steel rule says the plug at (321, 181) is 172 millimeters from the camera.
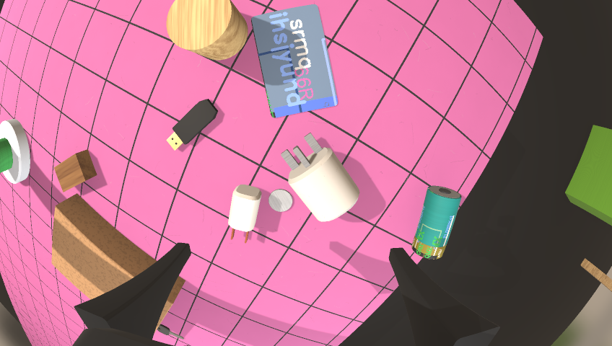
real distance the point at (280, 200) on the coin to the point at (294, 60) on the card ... 116 millimeters
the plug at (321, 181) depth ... 172 millimeters
